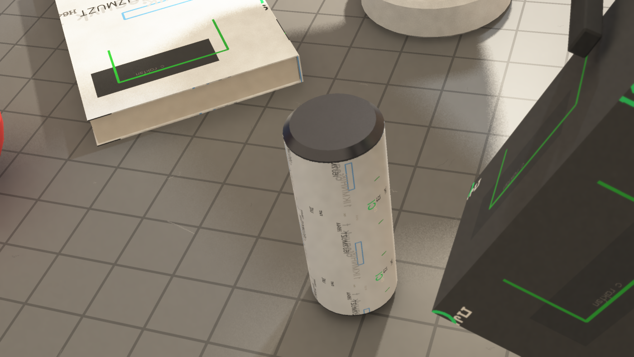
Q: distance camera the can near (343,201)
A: 45.3 centimeters
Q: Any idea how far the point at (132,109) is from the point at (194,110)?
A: 4.9 centimeters
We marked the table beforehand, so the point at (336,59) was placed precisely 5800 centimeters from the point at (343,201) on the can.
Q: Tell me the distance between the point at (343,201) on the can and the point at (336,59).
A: I think there's been a mix-up: it looks like 28.3 centimeters, not 5800 centimeters.
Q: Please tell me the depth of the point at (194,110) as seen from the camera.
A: 68.1 centimeters
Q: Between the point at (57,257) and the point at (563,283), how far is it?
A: 40 centimeters
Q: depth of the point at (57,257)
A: 58.9 centimeters
